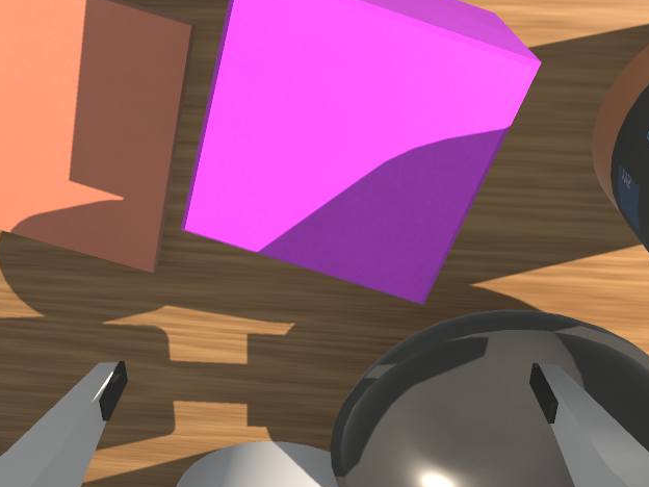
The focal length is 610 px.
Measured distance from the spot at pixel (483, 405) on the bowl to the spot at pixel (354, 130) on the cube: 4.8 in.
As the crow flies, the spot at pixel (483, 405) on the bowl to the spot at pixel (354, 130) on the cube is 4.8 in.
